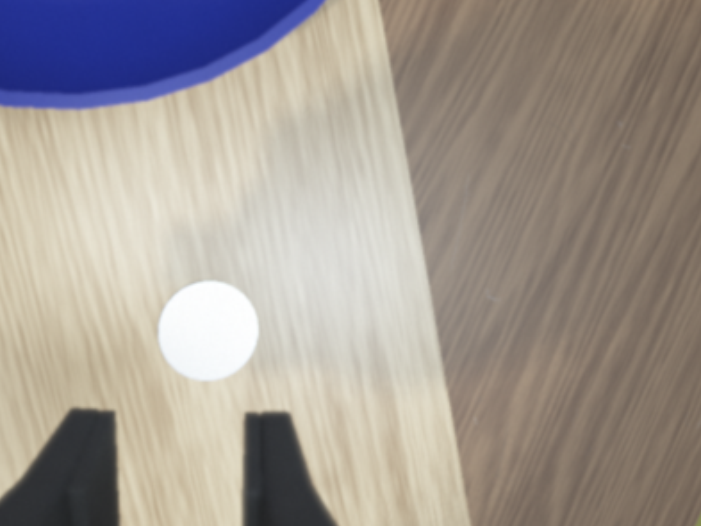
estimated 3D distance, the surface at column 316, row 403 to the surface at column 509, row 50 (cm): 11
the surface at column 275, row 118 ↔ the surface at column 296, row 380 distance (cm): 6.8
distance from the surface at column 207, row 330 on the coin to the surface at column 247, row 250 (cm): 2.3
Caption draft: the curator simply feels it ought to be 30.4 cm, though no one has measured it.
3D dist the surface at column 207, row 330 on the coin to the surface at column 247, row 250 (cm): 2.3
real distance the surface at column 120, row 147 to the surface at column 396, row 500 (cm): 12
